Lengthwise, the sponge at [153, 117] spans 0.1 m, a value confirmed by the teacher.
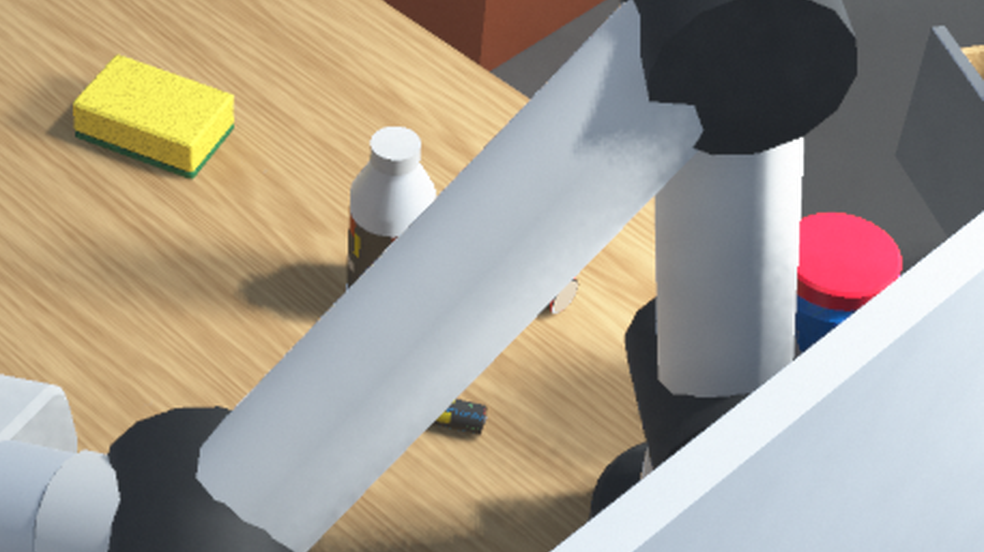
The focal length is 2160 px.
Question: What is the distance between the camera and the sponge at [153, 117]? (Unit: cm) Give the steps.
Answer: True span ≈ 10.0 cm, as given
Edges: (84, 92), (224, 141)
Span in the image = √((224 − 84)² + (141 − 92)²) = 148 px
Depth = focal length × true span / span in the image = 2160 × 10.0 / 148 = 145.9 cm
